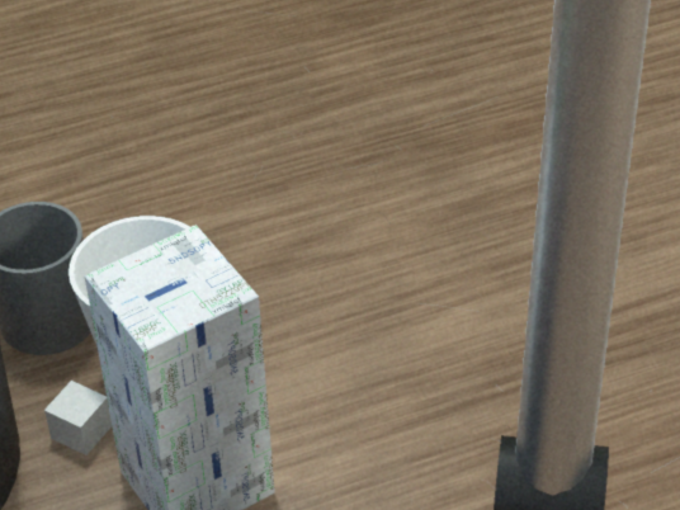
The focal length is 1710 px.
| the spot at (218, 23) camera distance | 144.4 cm |
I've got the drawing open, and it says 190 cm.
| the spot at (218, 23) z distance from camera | 190 cm |
